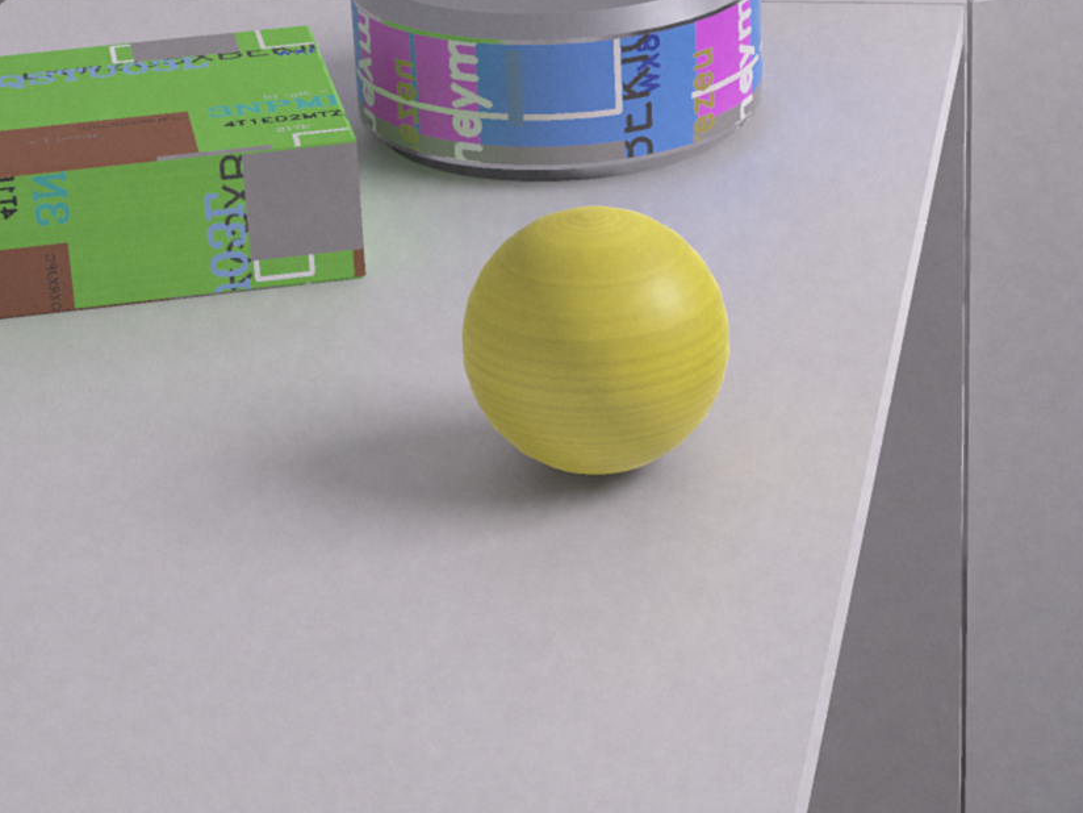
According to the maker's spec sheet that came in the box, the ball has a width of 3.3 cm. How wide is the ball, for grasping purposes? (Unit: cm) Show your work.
Physical span = 3.3 cm (given)
No estimate is needed, so the answer is 3.3 cm.
